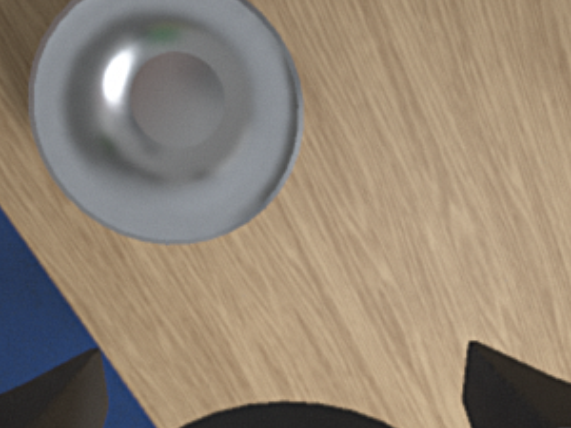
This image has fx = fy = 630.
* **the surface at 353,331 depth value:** 45 centimeters
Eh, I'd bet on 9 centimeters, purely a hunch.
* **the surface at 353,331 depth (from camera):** 45 centimeters
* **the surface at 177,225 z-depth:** 37 centimeters
